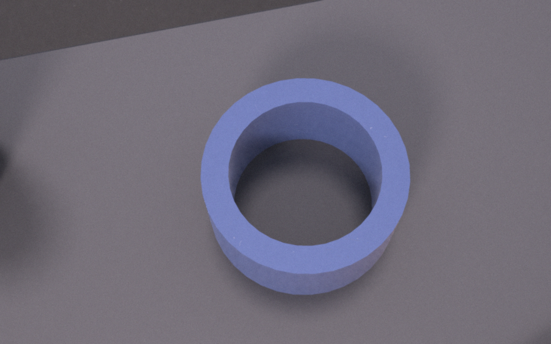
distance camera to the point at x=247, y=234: 36.8 cm
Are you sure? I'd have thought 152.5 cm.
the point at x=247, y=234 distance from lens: 36.8 cm
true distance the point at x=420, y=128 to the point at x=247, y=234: 13.1 cm
